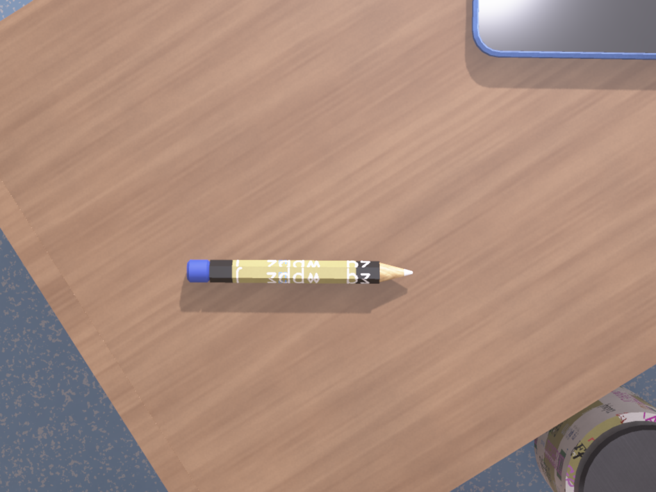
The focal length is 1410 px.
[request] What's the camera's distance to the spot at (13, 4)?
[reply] 74.4 centimetres
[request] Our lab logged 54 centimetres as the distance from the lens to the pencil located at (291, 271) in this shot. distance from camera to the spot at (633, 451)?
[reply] 62.3 centimetres
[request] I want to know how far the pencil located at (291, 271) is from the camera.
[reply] 54 centimetres
